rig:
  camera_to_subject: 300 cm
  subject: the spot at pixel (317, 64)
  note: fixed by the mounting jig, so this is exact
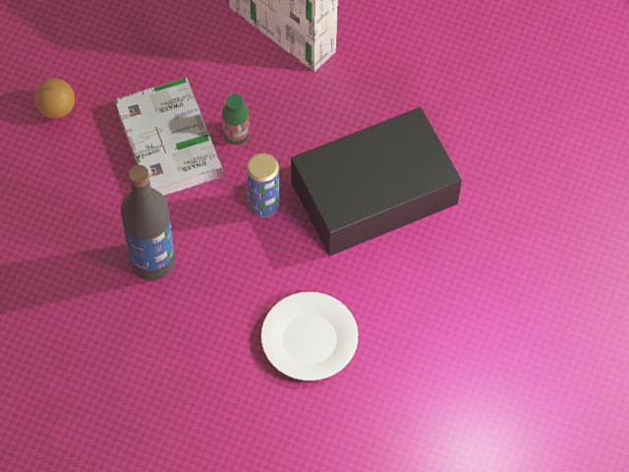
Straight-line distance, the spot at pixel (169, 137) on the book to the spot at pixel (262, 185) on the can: 21 cm.
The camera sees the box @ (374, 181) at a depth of 283 cm.
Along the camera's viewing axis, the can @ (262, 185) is 279 cm out.
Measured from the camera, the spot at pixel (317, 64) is 300 cm away.
